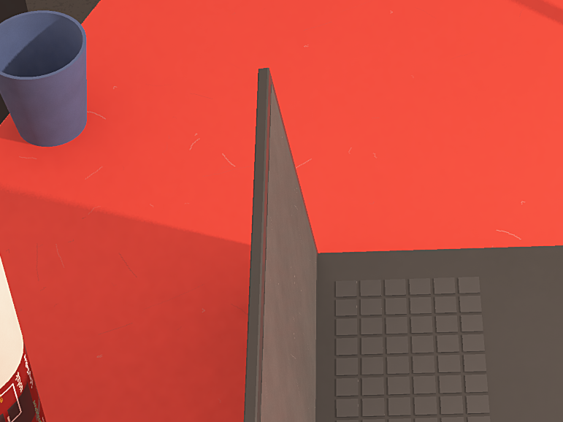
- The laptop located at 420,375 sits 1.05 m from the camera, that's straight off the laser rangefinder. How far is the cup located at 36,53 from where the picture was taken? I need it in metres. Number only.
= 1.23
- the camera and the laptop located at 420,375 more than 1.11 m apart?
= No.
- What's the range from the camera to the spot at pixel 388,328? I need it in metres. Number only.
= 1.08
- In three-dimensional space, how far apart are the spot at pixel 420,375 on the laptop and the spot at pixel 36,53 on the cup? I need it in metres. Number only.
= 0.38
